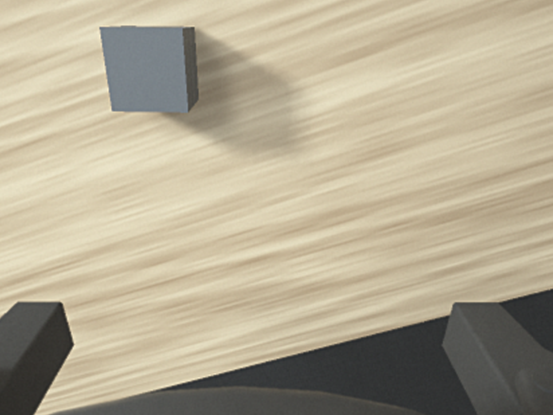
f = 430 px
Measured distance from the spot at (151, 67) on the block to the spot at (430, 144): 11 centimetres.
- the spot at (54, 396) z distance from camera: 22.5 centimetres
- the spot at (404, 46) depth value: 15.9 centimetres
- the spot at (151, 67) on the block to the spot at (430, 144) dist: 11 centimetres
